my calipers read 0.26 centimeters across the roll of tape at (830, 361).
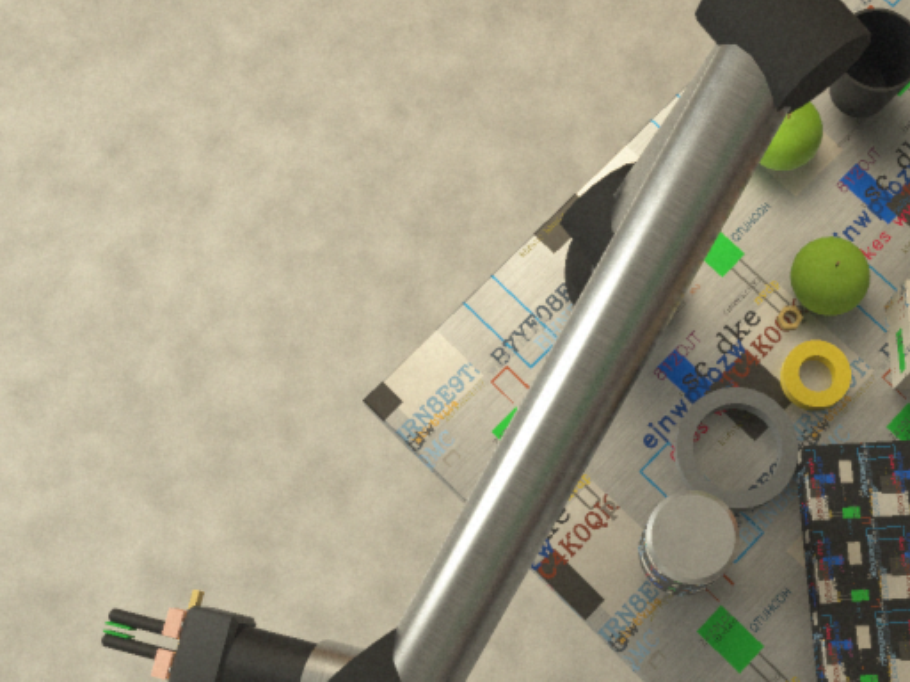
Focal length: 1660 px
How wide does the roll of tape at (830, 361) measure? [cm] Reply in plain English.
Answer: I think there's been a mix-up: it looks like 6 centimeters, not 0.26 centimeters.
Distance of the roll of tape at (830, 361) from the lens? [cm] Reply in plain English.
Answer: The roll of tape at (830, 361) sits about 144 centimeters away.
